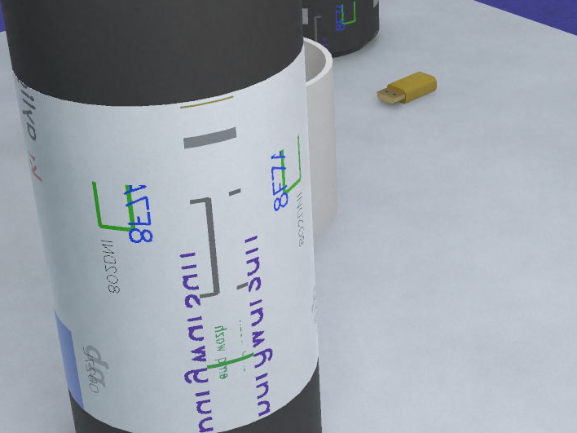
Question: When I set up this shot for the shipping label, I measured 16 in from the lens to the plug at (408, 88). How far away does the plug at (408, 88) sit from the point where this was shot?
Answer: From what you told me, 16 in.

